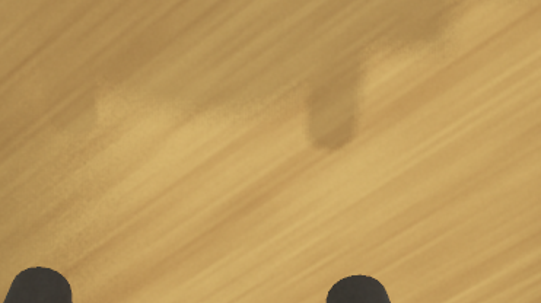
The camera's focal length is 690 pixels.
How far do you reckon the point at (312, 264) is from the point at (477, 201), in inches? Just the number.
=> 1.2
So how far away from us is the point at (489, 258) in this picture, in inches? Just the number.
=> 4.9
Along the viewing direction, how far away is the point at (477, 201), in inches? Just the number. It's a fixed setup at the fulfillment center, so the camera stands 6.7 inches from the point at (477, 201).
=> 6.7
